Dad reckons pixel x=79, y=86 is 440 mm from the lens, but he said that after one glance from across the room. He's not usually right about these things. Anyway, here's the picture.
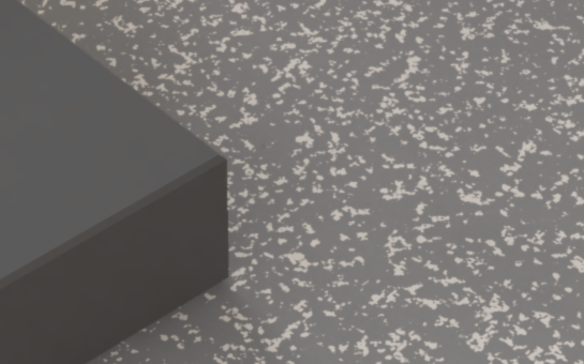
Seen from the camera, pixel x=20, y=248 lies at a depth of 322 mm.
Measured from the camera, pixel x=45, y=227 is 325 mm away.
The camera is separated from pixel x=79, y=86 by 347 mm.
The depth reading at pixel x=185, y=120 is 379 mm.
